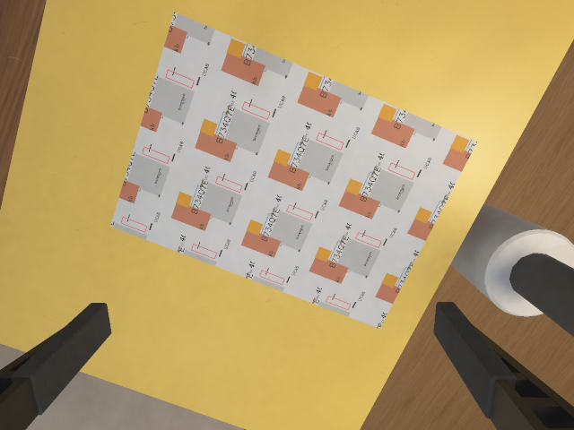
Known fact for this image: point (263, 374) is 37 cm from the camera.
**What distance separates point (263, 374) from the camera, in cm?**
37 cm.

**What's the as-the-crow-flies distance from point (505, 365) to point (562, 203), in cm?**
101.1 cm

